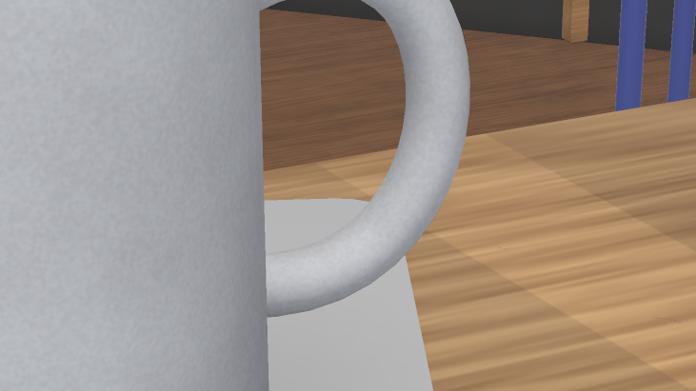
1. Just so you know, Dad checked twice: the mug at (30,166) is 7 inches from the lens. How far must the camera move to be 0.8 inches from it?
6.2 inches
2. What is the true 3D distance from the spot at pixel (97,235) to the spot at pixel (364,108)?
76 inches
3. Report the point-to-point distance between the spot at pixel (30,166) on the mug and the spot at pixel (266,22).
88.7 inches
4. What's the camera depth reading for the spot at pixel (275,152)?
78.1 inches
